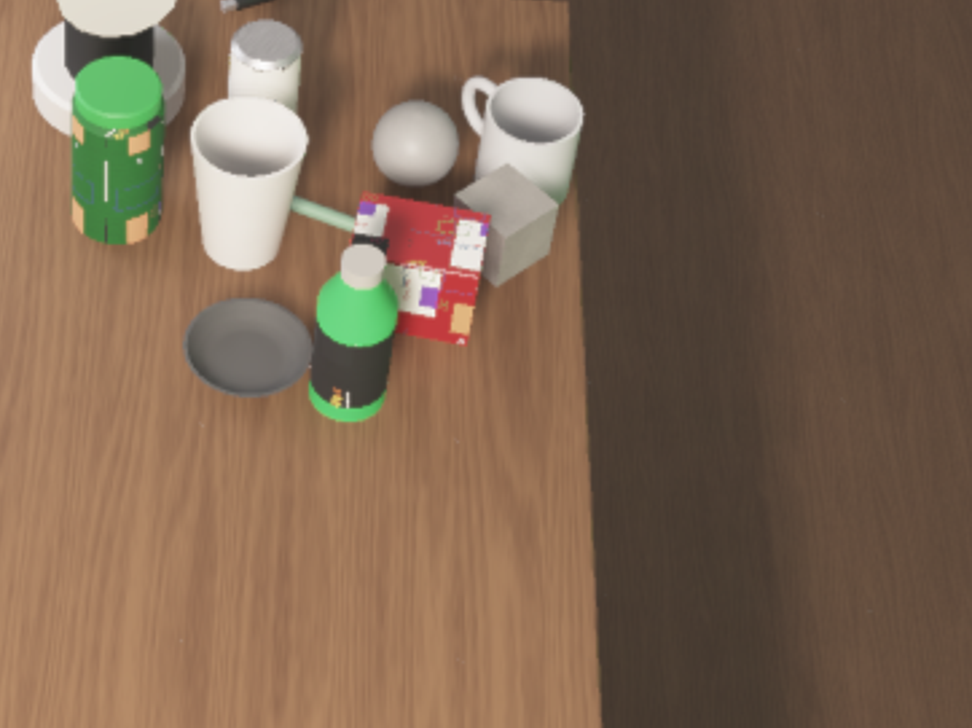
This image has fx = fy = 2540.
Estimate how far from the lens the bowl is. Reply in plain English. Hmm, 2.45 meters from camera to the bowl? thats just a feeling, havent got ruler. In camera coordinates, the bowl has a depth of 1.87 meters.
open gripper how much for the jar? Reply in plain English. The jar measures 0.06 meters across.
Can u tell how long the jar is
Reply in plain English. The true length of the jar, not its pixel size, is 0.15 meters.
